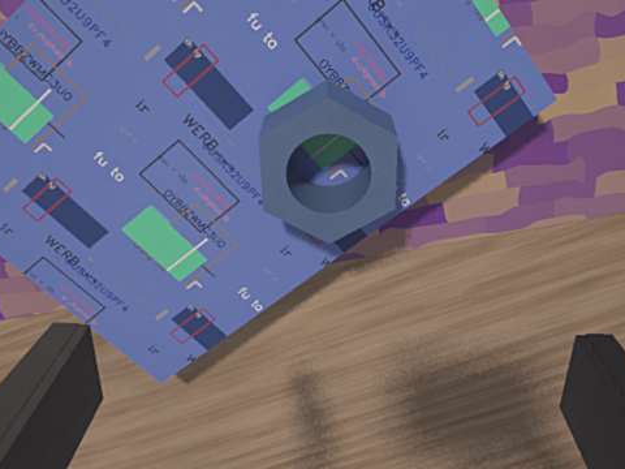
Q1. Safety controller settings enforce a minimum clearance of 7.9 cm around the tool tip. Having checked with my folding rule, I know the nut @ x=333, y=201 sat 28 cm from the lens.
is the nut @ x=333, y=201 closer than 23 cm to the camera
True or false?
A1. False.

